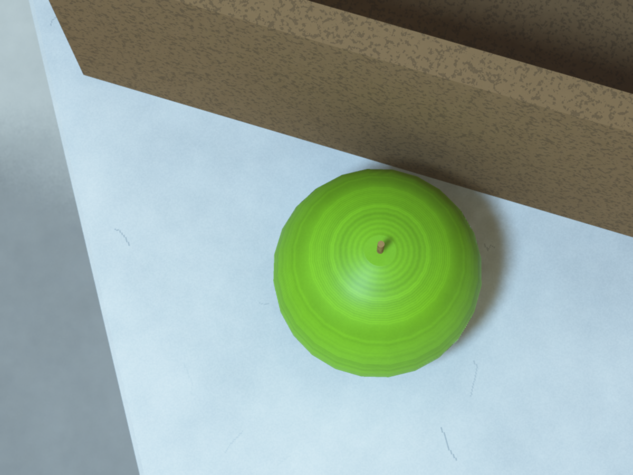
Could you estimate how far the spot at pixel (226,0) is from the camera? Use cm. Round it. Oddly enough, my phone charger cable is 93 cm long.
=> 52
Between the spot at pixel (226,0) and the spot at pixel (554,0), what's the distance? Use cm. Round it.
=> 18
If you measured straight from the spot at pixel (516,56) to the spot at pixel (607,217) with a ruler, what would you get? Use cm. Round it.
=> 8
